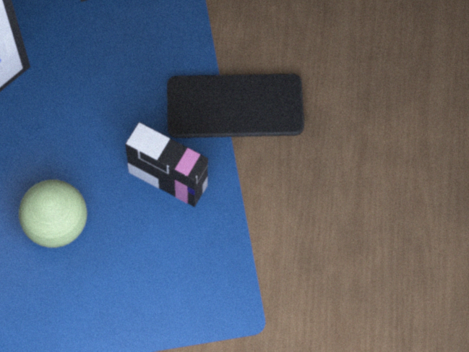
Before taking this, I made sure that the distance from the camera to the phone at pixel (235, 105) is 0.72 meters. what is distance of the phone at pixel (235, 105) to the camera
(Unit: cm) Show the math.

Depth ≈ 72.0 cm (from the question)
So the depth is 72.0 cm.
